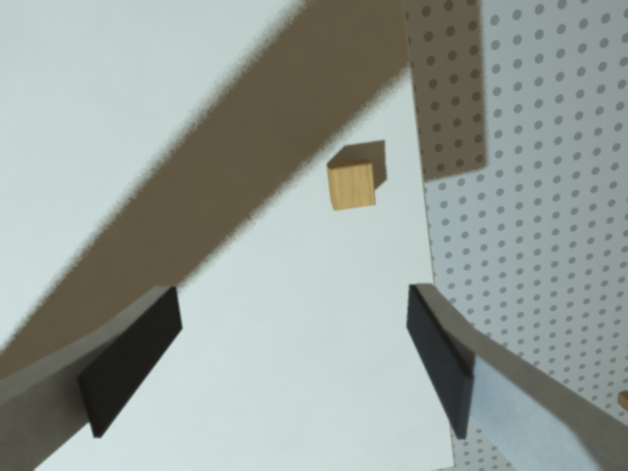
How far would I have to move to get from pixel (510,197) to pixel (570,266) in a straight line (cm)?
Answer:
About 33.3 centimetres.
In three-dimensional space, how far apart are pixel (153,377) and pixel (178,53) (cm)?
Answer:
About 24 centimetres.
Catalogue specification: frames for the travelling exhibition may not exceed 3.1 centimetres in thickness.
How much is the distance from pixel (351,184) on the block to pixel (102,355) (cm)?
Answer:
About 14.9 centimetres.
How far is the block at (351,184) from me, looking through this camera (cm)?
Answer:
About 18.9 centimetres.
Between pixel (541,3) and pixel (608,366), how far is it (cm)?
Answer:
About 123.6 centimetres.
